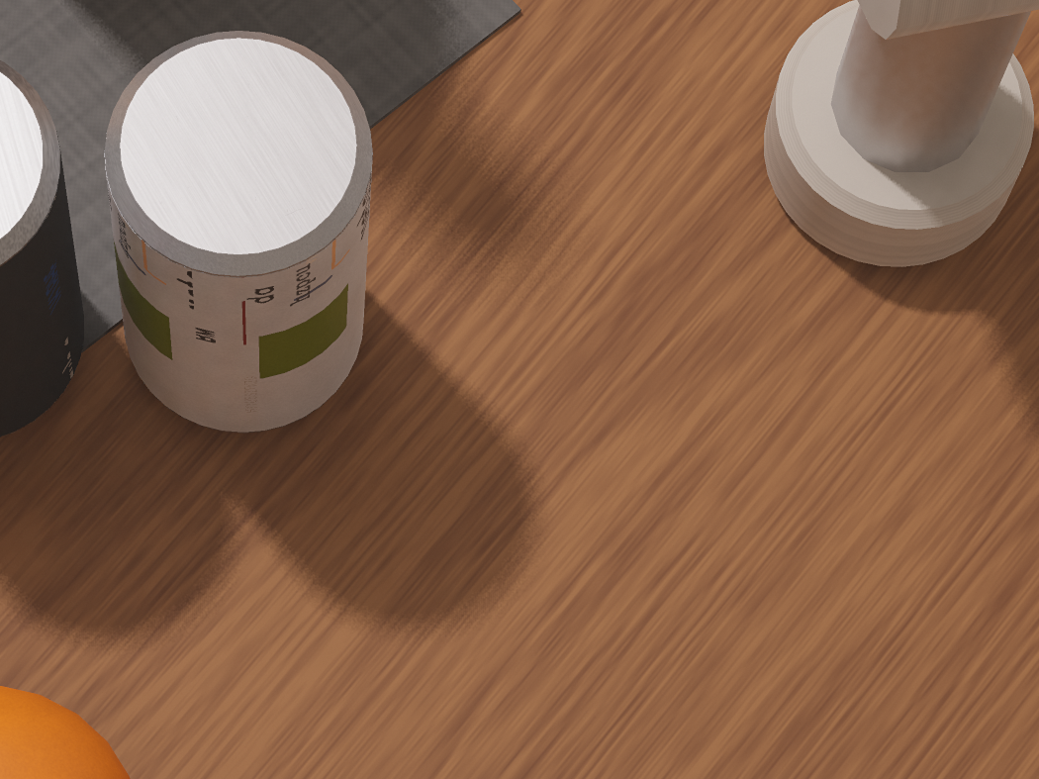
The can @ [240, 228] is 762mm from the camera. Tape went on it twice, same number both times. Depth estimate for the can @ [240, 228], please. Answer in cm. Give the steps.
Distance from the camera ≈ 76.2 cm (as stated)
So the depth is 76.2 cm.
